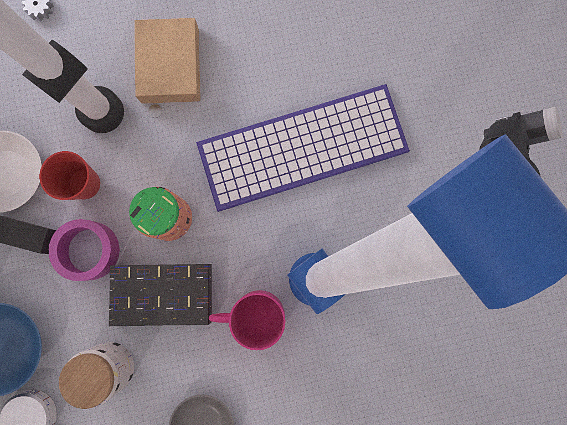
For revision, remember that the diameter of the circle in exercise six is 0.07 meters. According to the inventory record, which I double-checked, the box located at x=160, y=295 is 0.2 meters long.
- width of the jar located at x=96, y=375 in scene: 0.1 meters
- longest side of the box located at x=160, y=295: 0.2 meters
